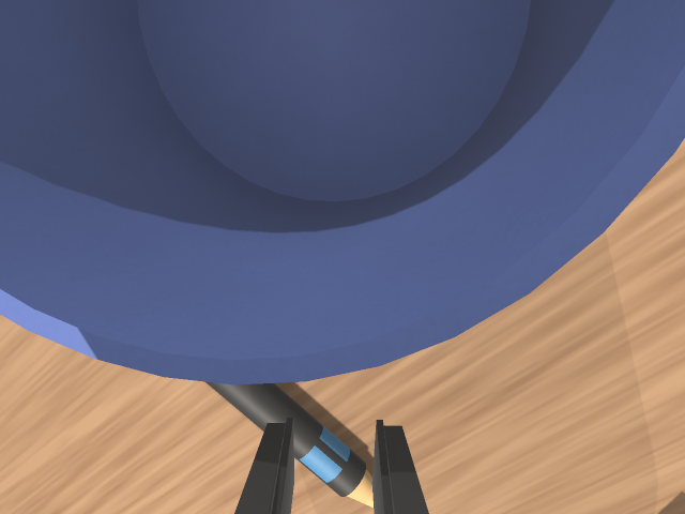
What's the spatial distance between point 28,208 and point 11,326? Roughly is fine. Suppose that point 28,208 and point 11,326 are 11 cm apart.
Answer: 11 cm
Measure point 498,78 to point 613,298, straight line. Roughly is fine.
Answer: 6 cm
